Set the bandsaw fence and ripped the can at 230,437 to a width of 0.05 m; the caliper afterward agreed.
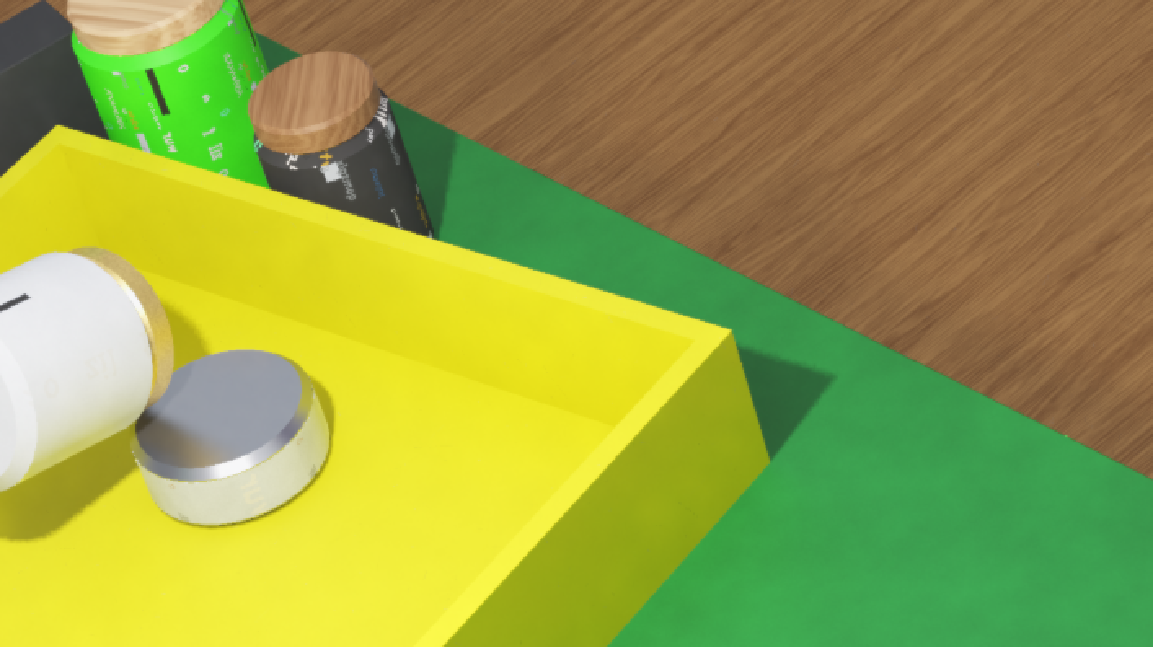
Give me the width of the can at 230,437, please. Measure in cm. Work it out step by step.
Real size ≈ 5.0 cm (as stated)
There's nothing to calculate: the width is 5.0 cm.
